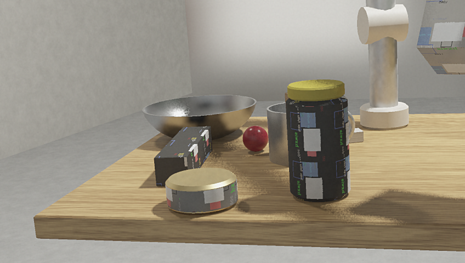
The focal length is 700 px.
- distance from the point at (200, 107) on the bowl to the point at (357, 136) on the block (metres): 0.328
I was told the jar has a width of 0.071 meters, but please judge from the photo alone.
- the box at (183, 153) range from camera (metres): 0.933
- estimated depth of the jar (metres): 0.796
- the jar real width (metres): 0.07
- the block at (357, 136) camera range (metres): 1.085
